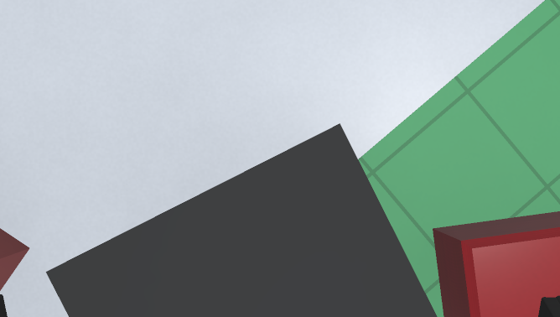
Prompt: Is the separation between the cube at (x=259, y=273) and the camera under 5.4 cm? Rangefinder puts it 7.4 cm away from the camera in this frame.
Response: no

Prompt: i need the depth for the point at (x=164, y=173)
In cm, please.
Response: Relative to the camera, the point at (x=164, y=173) sits at a depth of 11.2 cm.

